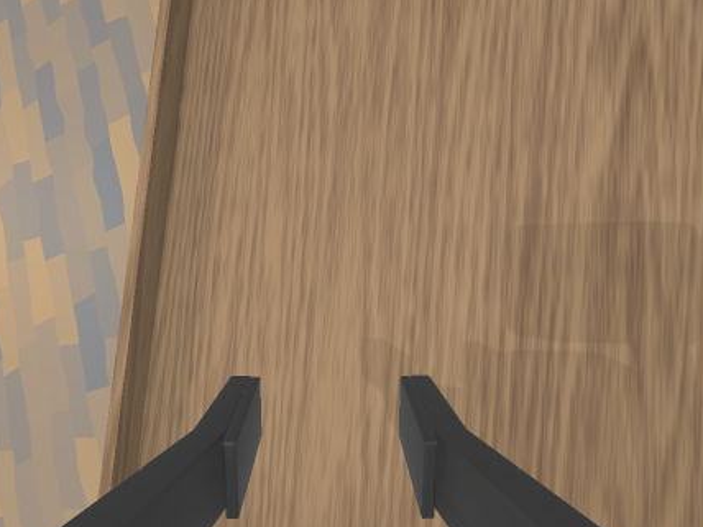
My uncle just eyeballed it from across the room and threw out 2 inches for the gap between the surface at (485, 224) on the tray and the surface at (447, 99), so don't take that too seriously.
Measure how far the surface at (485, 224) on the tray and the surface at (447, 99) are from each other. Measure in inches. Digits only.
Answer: 2.2
